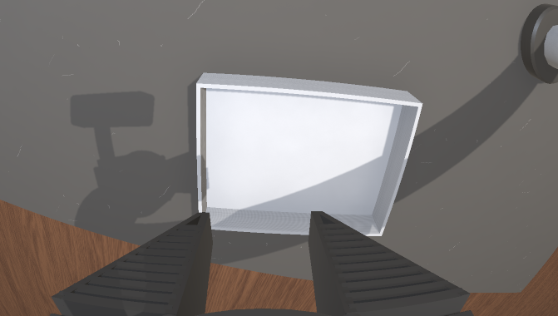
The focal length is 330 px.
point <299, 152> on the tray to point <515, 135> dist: 10.7 in
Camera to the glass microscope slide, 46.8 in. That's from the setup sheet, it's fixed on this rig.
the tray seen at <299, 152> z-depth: 12.9 in
